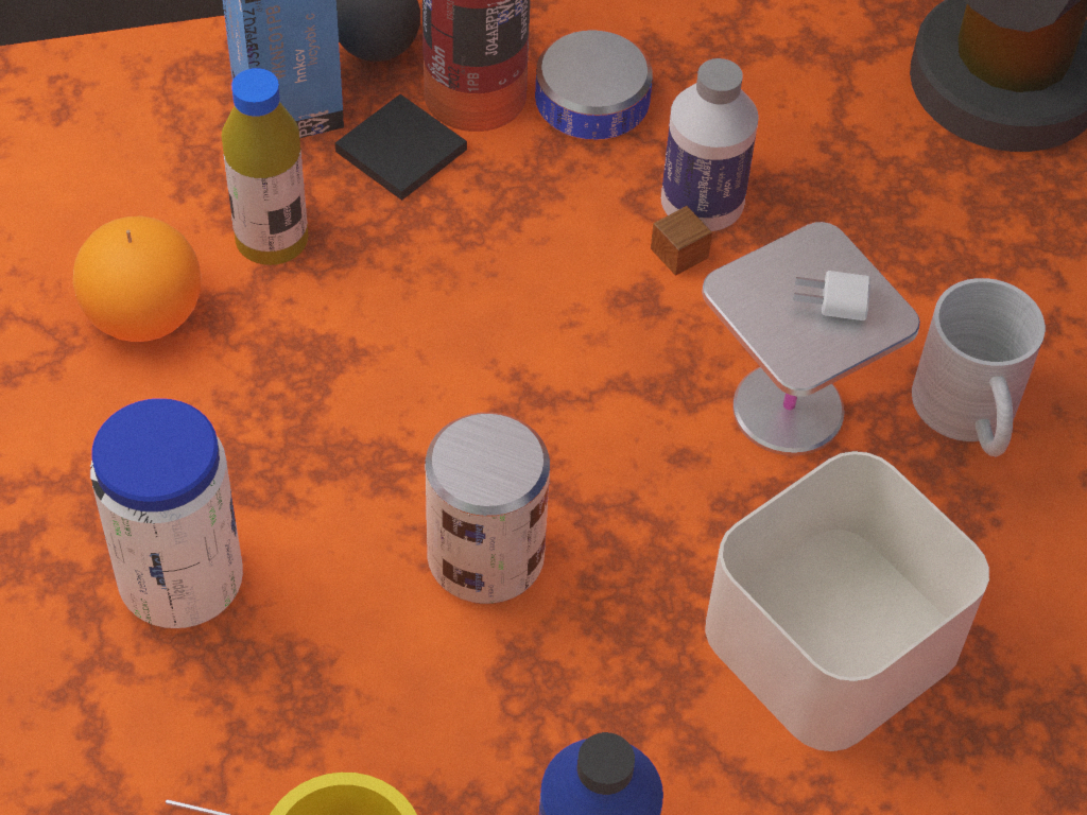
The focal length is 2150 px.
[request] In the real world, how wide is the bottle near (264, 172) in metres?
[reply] Approx. 0.05 m.
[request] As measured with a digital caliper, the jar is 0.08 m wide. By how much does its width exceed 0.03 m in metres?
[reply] 0.05 m.
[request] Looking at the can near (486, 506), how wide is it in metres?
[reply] Approx. 0.08 m.
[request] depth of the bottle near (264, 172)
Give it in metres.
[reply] Approx. 1.49 m.
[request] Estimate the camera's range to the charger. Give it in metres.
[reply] Approx. 1.39 m.
